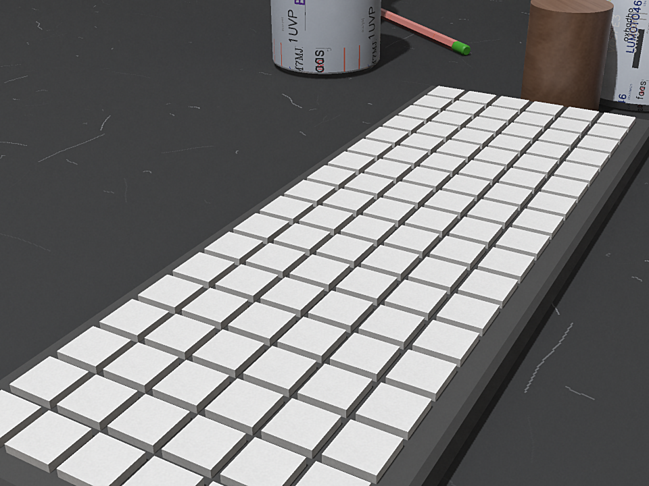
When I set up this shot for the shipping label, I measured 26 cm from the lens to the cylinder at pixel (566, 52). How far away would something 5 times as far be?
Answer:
130 cm.
